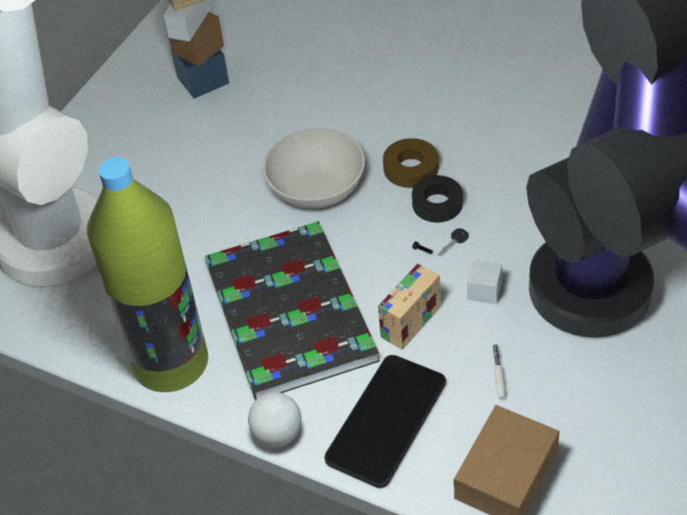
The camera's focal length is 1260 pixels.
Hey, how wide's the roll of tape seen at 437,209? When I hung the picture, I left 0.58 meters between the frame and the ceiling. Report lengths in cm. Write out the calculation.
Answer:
Depth ≈ 153.0 cm
Endpoints: (412, 198), (462, 198)
Apparent size = 462 − 412 = 50 px
Real size = depth × apparent size / focal length = 153.0 × 50 / 1260 = 6.1 cm
